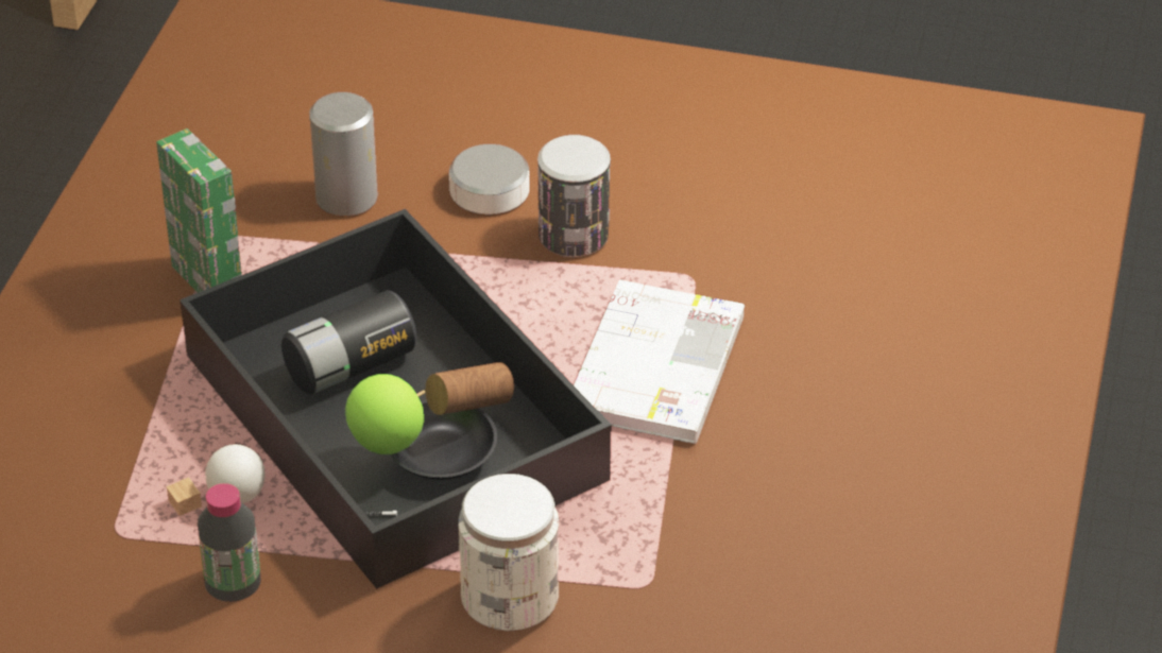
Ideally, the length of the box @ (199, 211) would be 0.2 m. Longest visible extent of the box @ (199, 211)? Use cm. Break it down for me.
Depth ≈ 278.5 cm
Endpoints: (190, 131), (210, 287)
Span in the image = √((210 − 190)² + (287 − 131)²) = 157 px
Focal length ≈ 2750 px
Real span = depth × span in the image / focal length = 278.5 × 157 / 2750 = 15.9 cm
